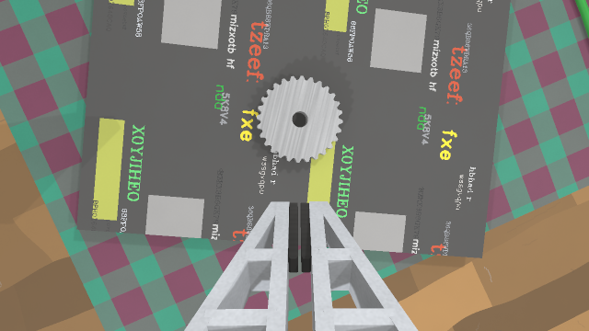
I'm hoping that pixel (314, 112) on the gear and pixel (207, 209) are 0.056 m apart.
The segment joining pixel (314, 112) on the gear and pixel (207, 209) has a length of 0.08 m.
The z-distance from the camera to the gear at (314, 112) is 0.214 m.
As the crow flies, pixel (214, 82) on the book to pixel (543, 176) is 0.211 m.
